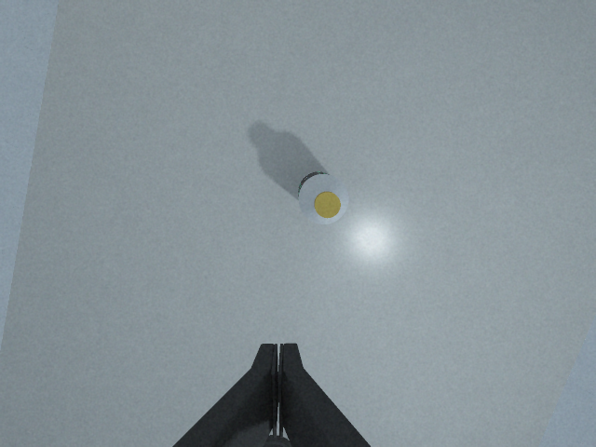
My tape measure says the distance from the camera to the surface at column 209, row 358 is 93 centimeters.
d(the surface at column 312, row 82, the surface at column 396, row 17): 22 centimeters
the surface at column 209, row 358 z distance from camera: 93 centimeters
